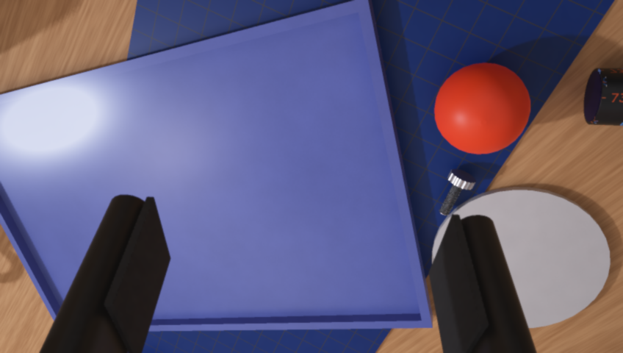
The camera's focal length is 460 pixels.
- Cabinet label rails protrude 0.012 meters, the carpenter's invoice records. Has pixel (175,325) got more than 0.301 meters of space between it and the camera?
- yes
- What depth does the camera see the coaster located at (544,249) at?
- The camera is 0.257 meters from the coaster located at (544,249).
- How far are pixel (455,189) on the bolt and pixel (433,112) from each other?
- Around 0.044 meters.
